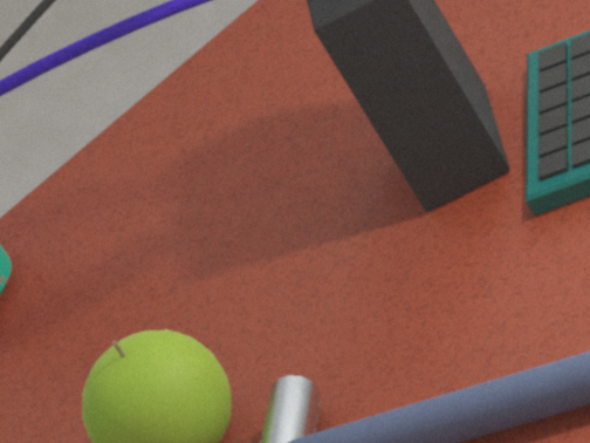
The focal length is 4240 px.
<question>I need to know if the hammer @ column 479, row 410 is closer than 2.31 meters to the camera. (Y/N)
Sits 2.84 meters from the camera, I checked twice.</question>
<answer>N</answer>
